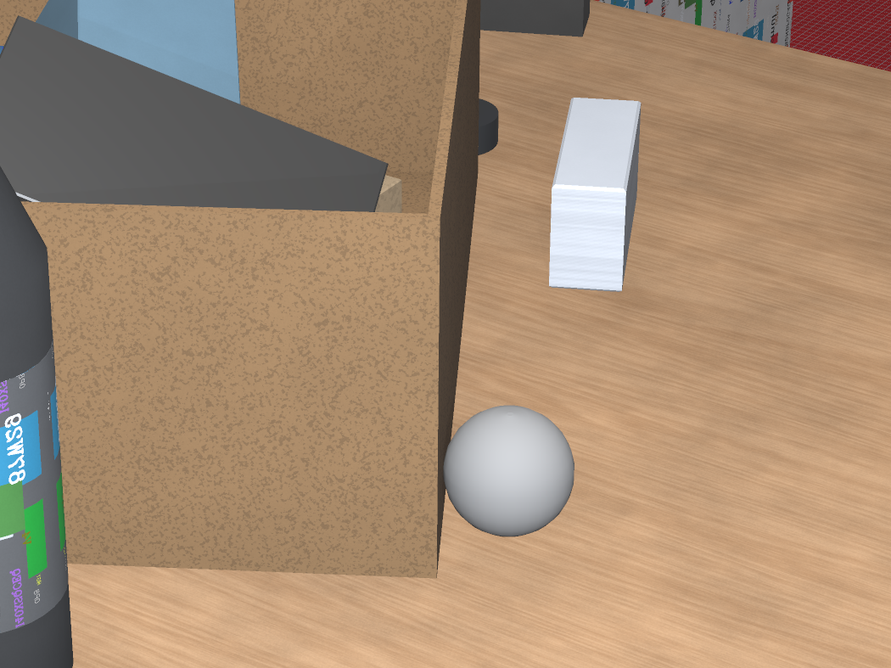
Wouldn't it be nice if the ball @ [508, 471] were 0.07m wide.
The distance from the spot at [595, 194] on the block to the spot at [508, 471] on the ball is 0.25m.
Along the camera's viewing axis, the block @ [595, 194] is 1.44m out.
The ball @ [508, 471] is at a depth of 1.23m.
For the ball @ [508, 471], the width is 0.06m.
